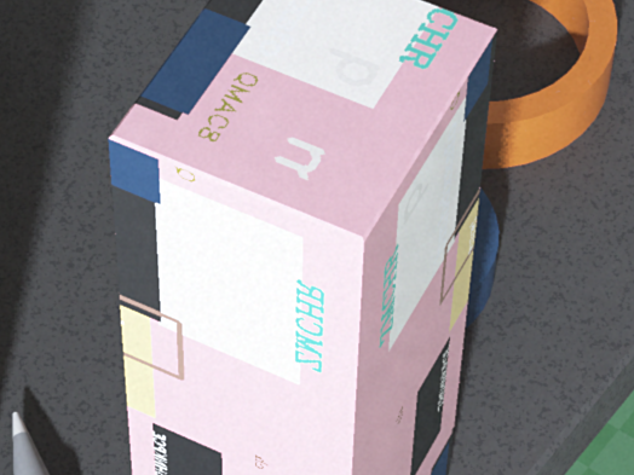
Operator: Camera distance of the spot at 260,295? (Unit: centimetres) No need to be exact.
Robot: 62 centimeters or so.
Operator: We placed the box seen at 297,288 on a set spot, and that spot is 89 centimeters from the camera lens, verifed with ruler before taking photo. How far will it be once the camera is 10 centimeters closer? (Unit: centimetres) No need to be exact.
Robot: It works out to 79 centimeters.
